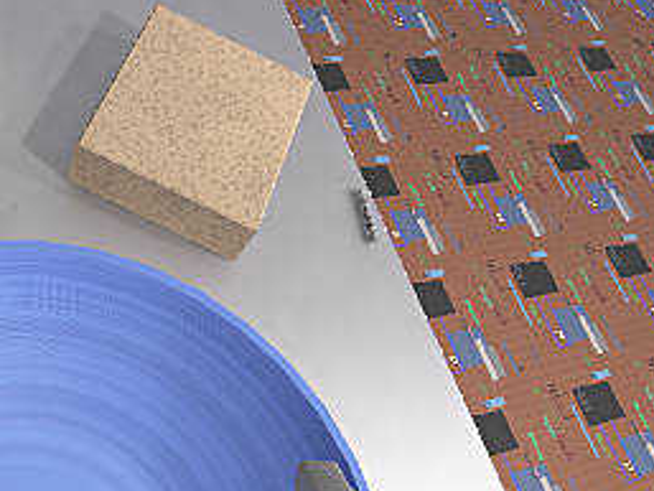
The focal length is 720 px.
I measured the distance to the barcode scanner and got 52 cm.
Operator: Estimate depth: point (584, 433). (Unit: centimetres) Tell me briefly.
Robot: The depth of point (584, 433) is 146.1 cm.
